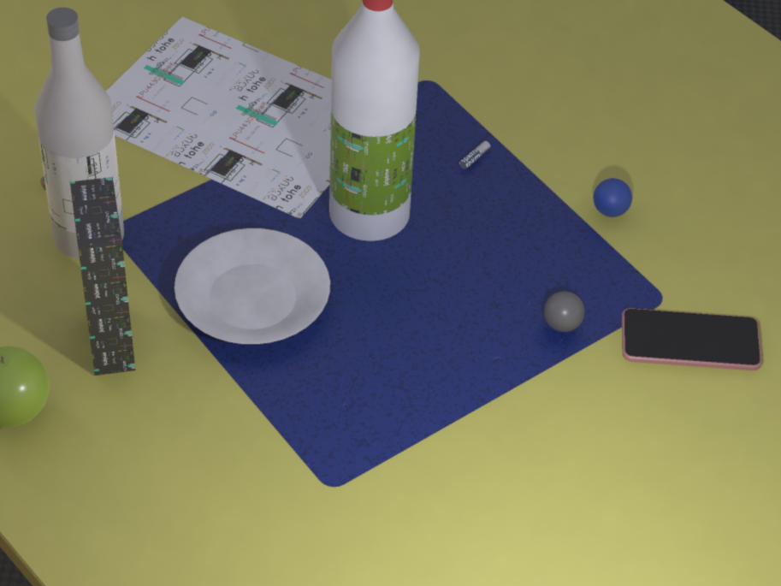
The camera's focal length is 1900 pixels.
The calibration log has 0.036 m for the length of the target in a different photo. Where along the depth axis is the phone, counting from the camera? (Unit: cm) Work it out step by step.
Physical size ≈ 14.2 cm
Edges: (622, 334), (759, 344)
Size in pixels = sqrt((759 - 622)^2 + (344 - 334)^2) = 137 px
Depth = focal length * physical size / size in pixels = 1900 * 14.2 / 137 = 196.9 cm
